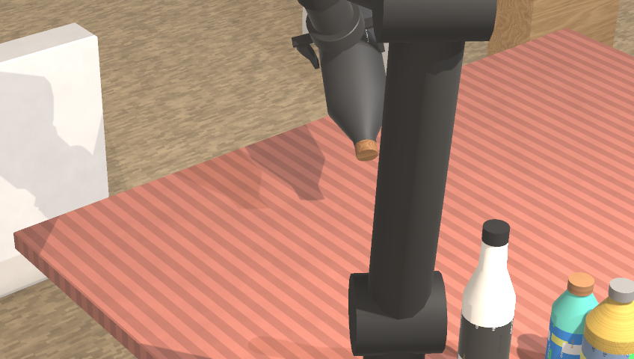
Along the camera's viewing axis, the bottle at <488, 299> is 1492 millimeters out.
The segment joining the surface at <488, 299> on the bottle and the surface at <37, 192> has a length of 1571 millimeters.
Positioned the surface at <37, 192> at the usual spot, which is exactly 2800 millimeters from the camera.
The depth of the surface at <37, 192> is 2800 millimeters.
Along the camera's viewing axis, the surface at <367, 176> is 1983 millimeters out.
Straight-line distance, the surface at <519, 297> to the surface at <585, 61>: 742 millimeters.
